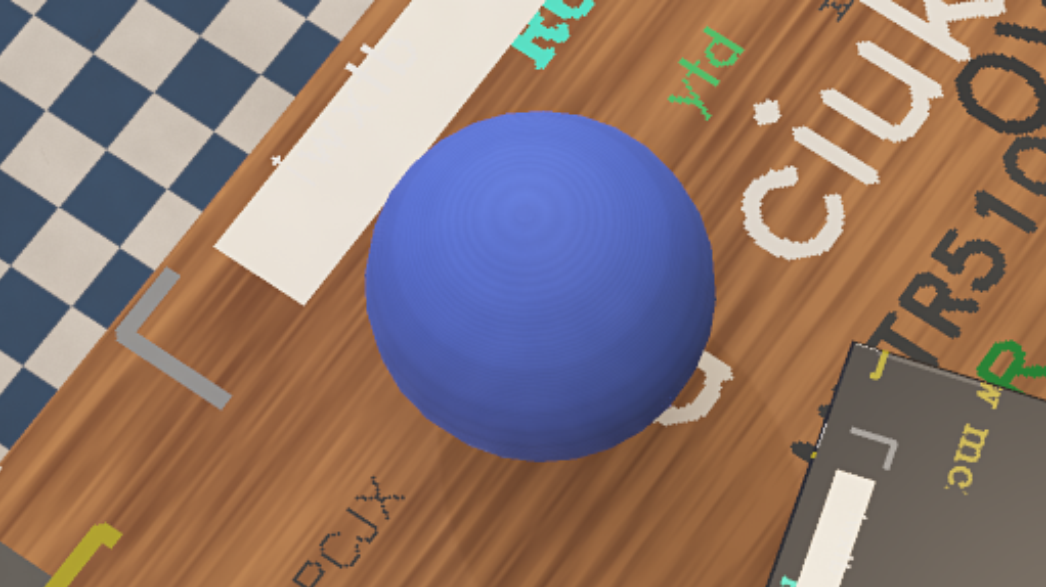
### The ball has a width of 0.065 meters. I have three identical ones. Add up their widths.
0.195 meters

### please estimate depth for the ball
0.567 meters

